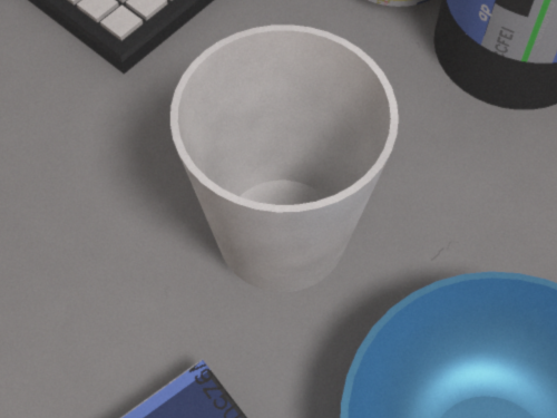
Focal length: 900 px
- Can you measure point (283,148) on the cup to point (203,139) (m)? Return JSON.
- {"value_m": 0.055}
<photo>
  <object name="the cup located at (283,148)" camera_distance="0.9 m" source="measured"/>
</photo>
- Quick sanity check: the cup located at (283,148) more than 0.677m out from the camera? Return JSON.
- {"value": true}
